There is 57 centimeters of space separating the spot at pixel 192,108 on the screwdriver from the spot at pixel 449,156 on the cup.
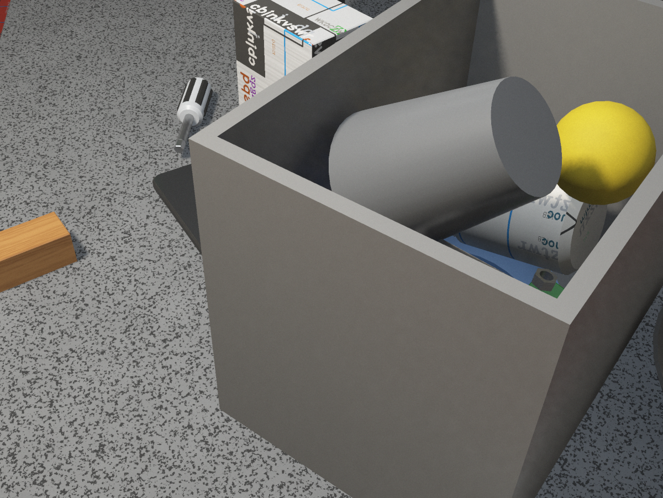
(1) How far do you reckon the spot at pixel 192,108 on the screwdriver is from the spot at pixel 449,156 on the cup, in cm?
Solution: 57 centimeters.
